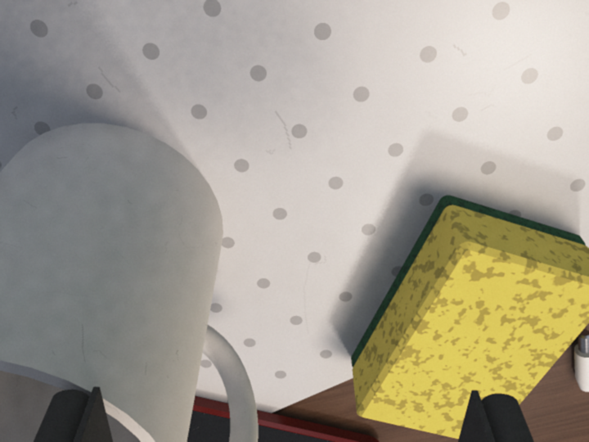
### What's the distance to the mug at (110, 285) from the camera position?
About 6 in from the camera.

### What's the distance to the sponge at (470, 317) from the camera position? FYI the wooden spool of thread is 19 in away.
About 8 in from the camera.

